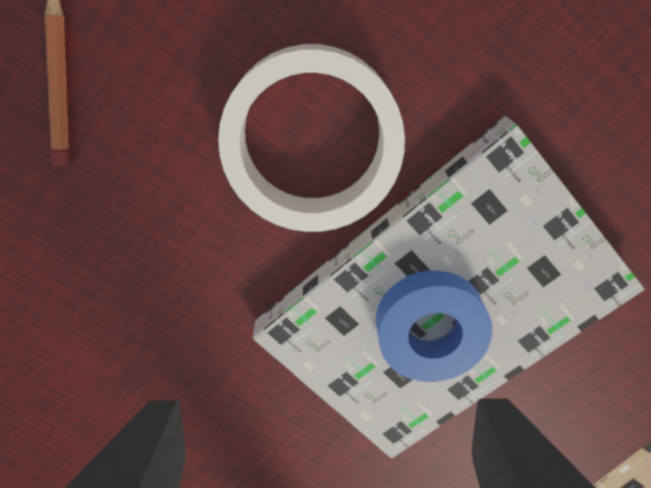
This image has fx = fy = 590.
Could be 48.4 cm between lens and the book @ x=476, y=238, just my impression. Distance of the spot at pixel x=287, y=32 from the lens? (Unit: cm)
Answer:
30.7 cm
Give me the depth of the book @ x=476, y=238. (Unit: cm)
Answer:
33.6 cm
